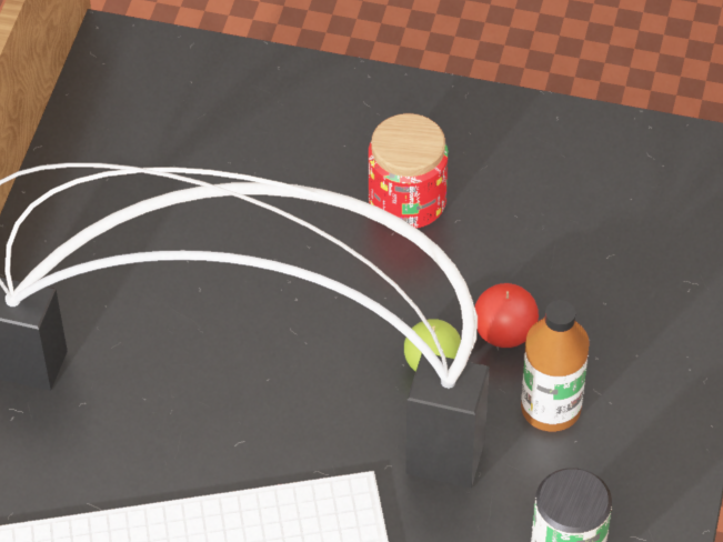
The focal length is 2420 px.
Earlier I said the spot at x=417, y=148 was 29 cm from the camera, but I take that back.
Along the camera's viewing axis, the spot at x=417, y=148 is 261 cm out.
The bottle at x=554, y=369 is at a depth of 242 cm.
